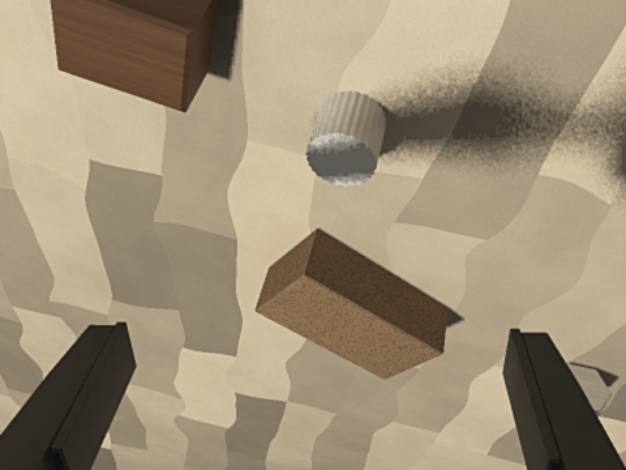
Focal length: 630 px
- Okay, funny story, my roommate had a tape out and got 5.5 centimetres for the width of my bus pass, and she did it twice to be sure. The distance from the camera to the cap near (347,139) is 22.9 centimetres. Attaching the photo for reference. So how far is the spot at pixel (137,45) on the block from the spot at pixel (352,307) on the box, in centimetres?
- 15.5 centimetres
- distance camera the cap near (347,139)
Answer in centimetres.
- 22.9 centimetres
